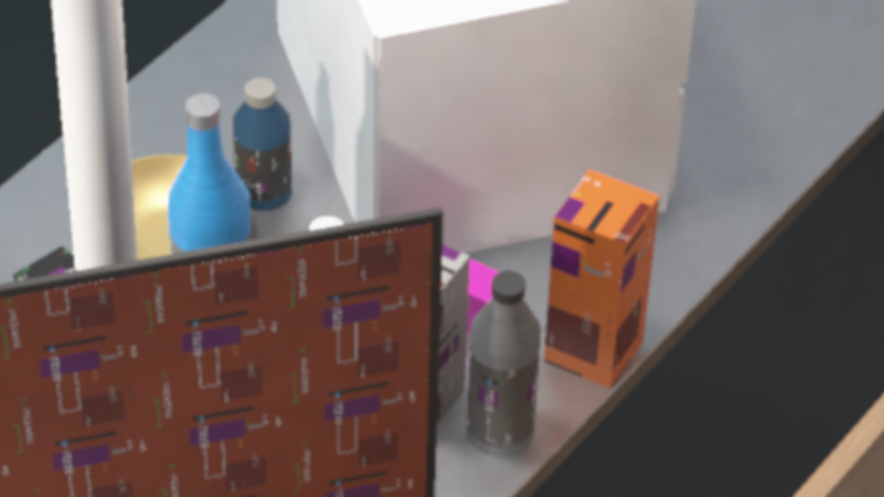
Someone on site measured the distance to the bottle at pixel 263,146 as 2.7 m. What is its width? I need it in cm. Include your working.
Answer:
Distance from the camera ≈ 270.0 cm, as given
Opposite edges: (233, 143), (291, 143)
Apparent size = 291 - 233 = 58 px
Focal length ≈ 2770 px
True size = distance from the camera · apparent size / focal length = 270.0 · 58 / 2770 = 5.7 cm
